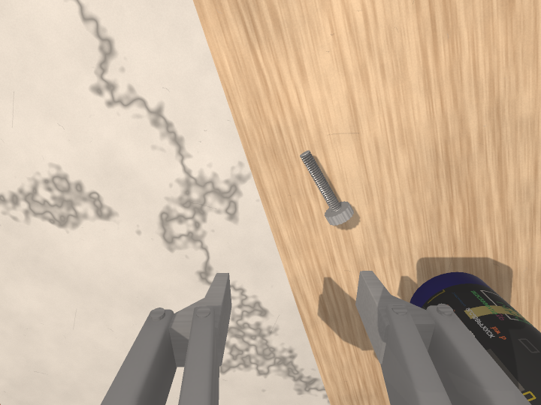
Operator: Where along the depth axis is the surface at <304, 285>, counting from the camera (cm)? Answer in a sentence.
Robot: The scene depth at the surface at <304, 285> is 23.3 centimetres.
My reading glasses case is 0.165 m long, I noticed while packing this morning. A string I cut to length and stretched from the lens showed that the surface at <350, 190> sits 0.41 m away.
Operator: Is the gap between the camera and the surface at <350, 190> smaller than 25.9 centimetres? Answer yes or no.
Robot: No
